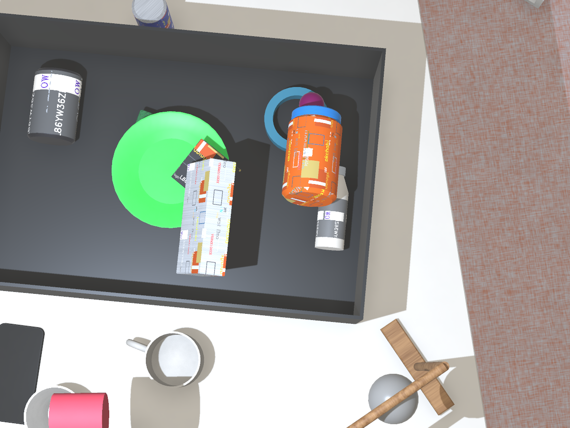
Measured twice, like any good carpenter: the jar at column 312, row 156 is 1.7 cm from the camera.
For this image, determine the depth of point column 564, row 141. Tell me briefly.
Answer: Looks like 2.63 metres.
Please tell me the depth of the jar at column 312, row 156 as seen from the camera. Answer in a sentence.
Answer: It looks closer to 1.73 metres, so I'd double-check that 1.7 cm.
